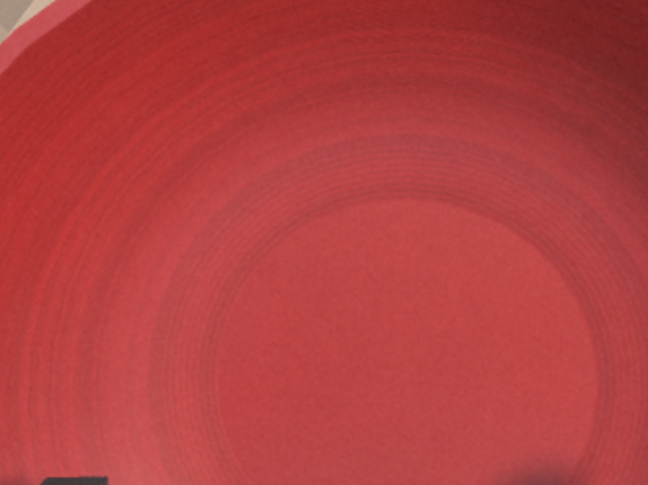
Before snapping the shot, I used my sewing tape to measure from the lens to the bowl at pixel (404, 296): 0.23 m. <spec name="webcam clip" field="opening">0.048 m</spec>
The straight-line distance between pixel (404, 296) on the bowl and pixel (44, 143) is 0.09 m.
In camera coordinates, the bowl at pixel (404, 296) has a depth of 0.23 m.
